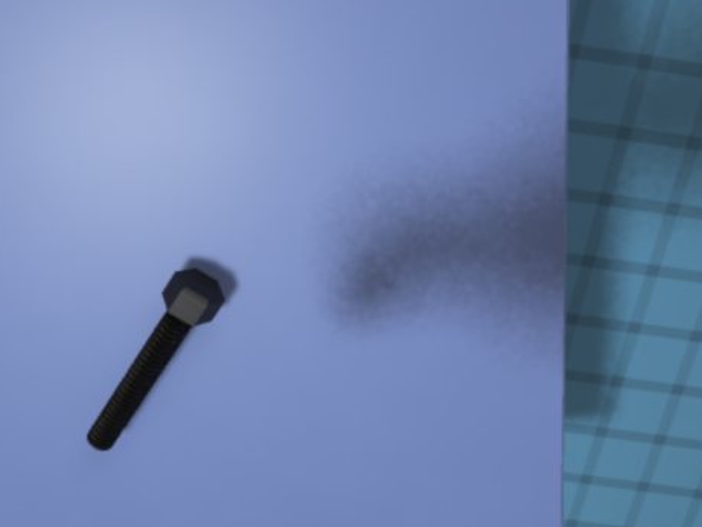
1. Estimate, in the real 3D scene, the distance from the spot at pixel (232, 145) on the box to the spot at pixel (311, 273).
My estimate is 3.8 cm.
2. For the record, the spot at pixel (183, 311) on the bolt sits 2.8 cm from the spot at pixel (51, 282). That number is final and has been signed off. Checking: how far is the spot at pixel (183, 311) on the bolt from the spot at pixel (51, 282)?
2.8 cm
